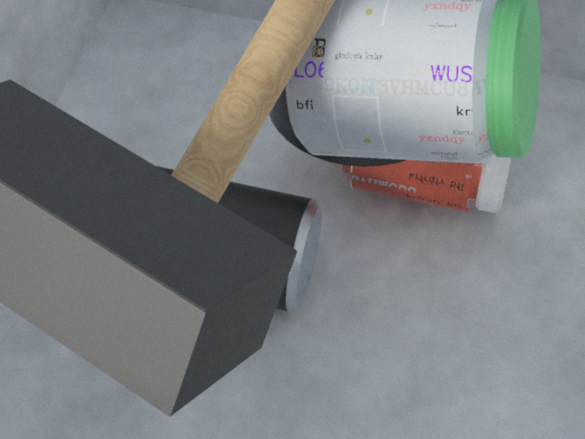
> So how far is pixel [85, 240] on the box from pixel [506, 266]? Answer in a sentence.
That's roughly 34.7 centimeters.
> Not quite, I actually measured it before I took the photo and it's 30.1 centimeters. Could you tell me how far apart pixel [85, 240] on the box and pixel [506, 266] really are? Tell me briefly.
30.1 centimeters
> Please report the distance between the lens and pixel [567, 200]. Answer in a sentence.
The camera is 72.7 centimeters from pixel [567, 200].
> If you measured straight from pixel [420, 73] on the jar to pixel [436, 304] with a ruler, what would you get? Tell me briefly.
Straight line: 17.1 centimeters.
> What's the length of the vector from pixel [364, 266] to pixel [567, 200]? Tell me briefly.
12 centimeters
